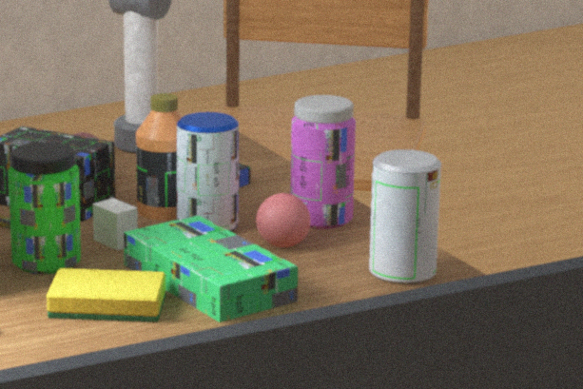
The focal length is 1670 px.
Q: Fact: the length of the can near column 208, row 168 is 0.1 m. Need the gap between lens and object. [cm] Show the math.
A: Physical size ≈ 10.0 cm, as given
Endpoints: (207, 112), (207, 219)
Apparent size = 219 − 112 = 107 px
Distance from the camera = focal length × physical size ÷ apparent size = 1670 × 10.0 ÷ 107 = 156.1 cm
